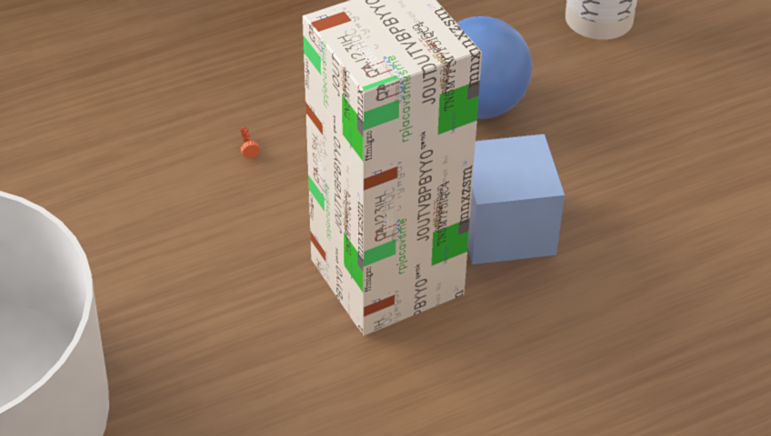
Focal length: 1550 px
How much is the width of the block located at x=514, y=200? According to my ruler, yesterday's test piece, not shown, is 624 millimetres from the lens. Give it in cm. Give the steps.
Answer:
Distance from the camera ≈ 91.0 cm
Edge pixels: (471, 203), (563, 193)
Size in pixels = √((563 - 471)² + (203 - 193)²) = 93 px
Physical size = distance from the camera · size in pixels / focal length = 91.0 · 93 / 1550 = 5.5 cm
